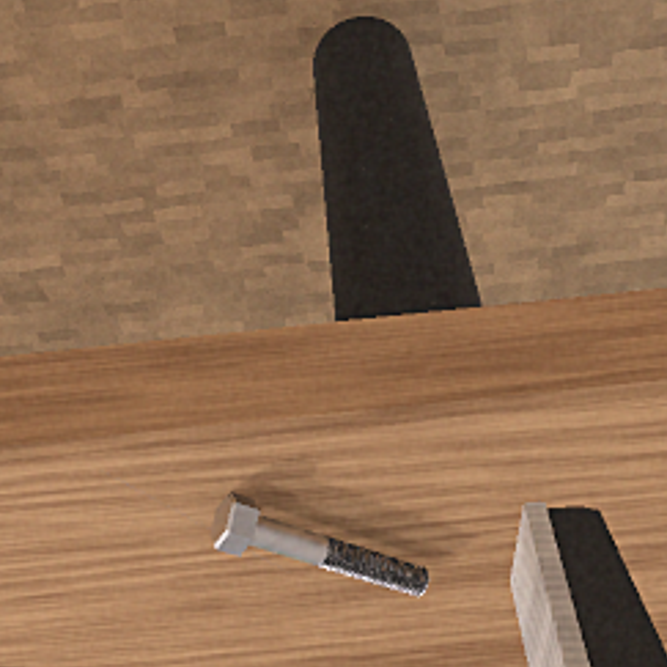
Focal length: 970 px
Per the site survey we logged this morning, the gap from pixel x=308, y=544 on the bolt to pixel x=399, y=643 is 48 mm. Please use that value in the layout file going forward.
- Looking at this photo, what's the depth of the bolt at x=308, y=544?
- The distance between the lens and the bolt at x=308, y=544 is 178 mm.
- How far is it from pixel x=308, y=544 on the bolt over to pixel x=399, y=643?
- The segment joining pixel x=308, y=544 on the bolt and pixel x=399, y=643 has a length of 48 mm.
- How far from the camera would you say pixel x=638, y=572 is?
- The distance between the lens and pixel x=638, y=572 is 200 mm.
